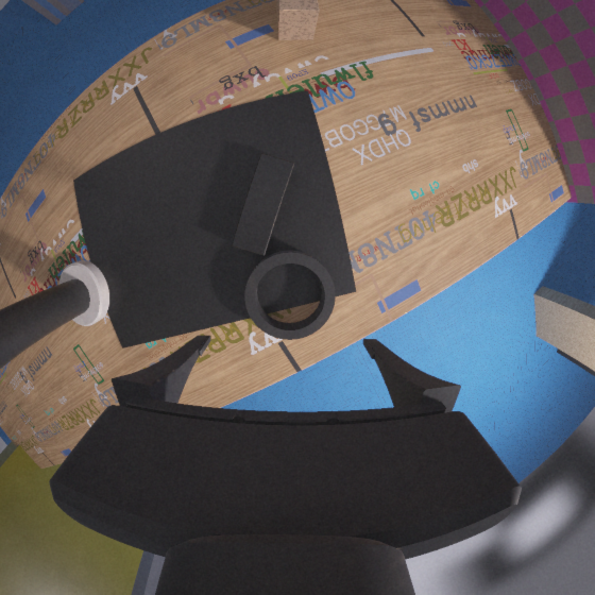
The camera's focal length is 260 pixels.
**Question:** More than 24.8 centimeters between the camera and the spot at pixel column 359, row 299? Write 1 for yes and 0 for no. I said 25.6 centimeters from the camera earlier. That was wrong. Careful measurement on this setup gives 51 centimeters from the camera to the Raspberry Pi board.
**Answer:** 1

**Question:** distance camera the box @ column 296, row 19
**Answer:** 17.6 centimeters

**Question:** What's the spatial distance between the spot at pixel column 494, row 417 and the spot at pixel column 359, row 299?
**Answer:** 221.6 centimeters

